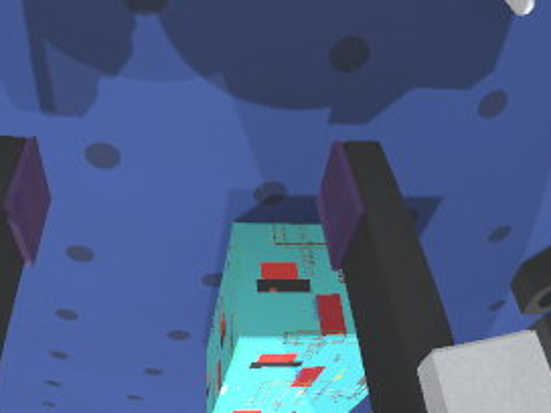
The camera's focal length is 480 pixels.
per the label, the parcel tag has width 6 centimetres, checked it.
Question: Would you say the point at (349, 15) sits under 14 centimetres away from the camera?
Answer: yes

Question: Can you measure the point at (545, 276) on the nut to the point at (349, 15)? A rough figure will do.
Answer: 16 centimetres

